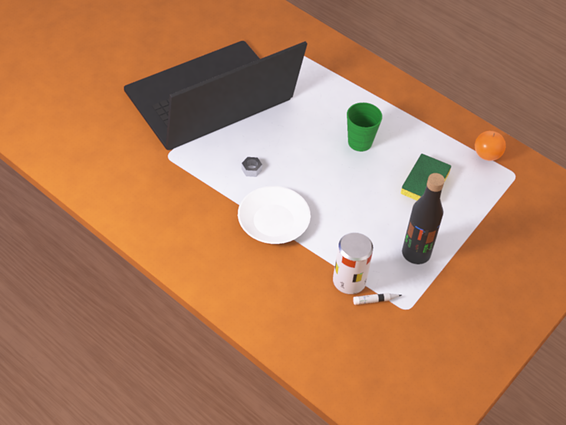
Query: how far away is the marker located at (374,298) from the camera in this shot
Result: 181 cm.
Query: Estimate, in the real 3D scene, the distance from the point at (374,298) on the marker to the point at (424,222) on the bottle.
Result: 18 cm.
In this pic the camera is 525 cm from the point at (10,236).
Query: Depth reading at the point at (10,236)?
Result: 525 cm.
